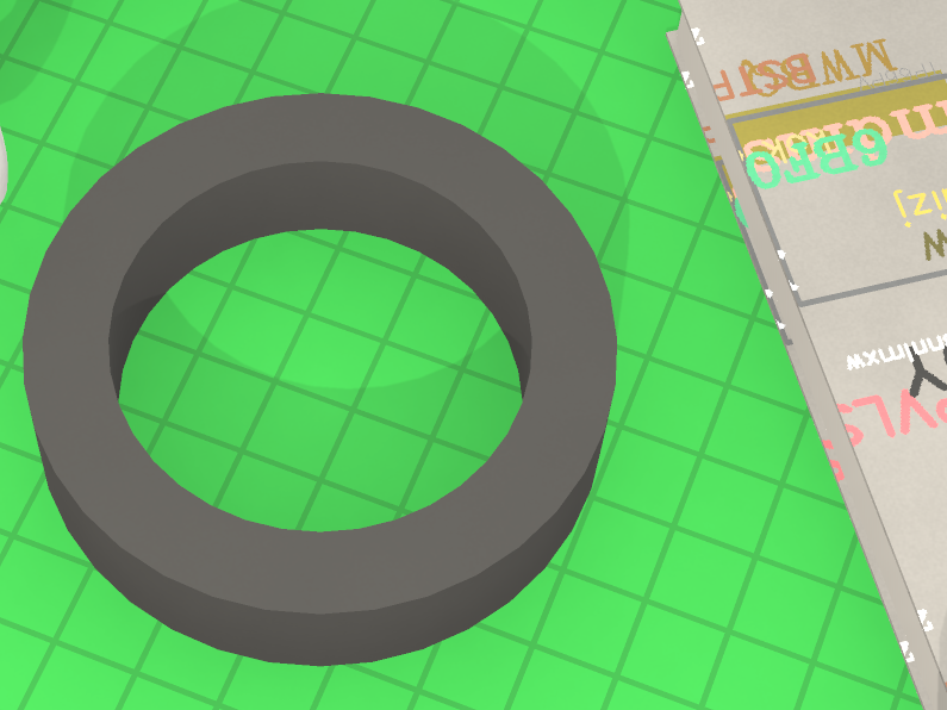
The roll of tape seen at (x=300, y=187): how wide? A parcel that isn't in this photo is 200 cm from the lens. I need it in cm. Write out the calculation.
Distance ≈ 43.7 cm
Opposite edges: (39, 444), (611, 312)
Size in the image = √((611 - 39)² + (444 - 312)²) = 587 px
Focal length ≈ 2460 px
Actual size = distance × size in the image / focal length = 43.7 × 587 / 2460 = 10.4 cm
